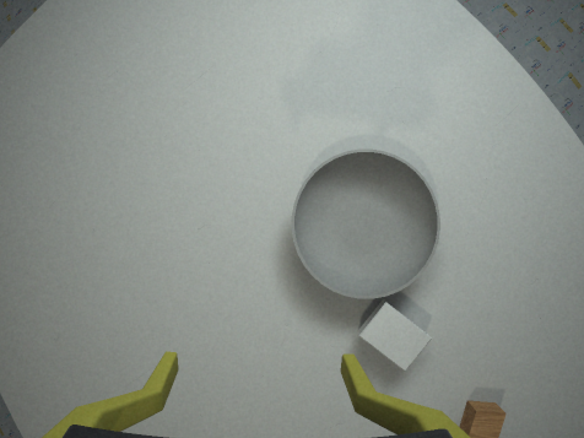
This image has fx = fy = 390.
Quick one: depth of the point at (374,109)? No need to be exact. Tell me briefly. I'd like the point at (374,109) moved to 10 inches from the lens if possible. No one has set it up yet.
Its depth is about 17 inches.
